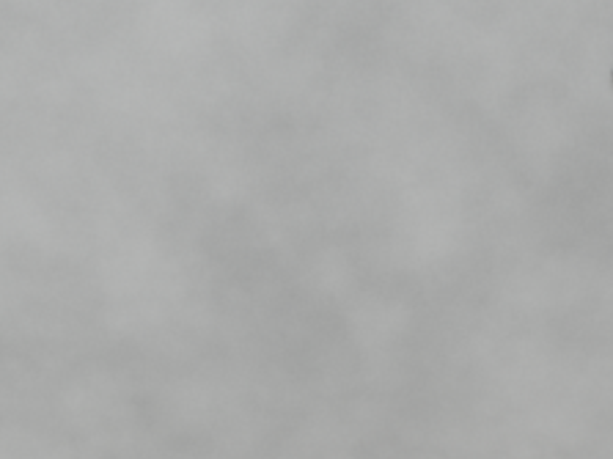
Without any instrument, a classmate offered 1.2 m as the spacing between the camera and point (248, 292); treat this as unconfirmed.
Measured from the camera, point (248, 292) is 0.322 m away.
